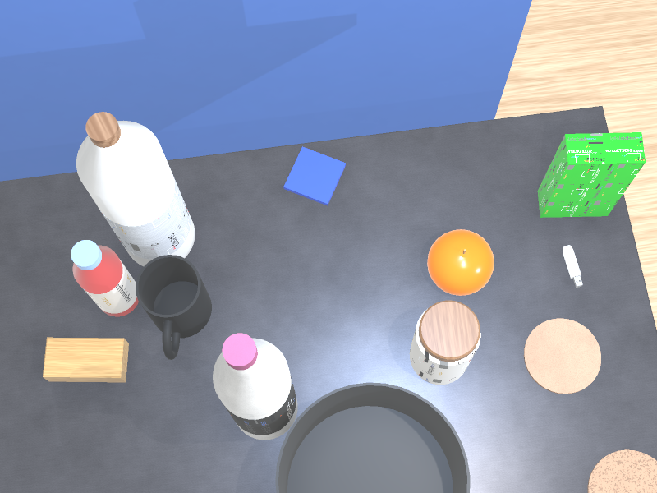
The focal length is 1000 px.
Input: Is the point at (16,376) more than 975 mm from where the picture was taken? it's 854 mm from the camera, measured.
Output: no
